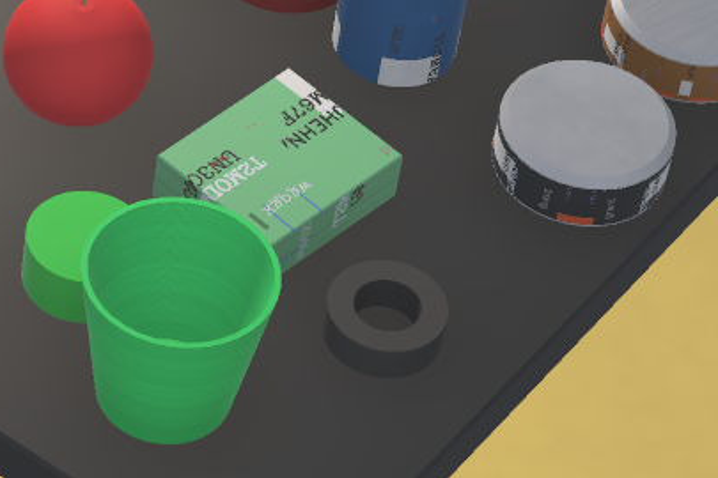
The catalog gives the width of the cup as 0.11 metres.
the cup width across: 0.11 metres
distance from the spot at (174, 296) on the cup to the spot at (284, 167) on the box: 0.13 metres
